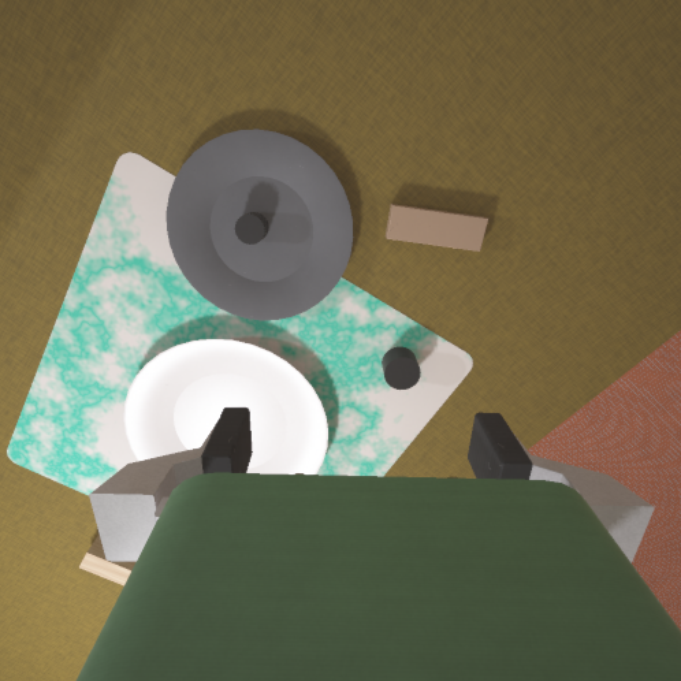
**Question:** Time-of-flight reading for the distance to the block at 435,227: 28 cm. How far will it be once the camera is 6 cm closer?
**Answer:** 22 cm

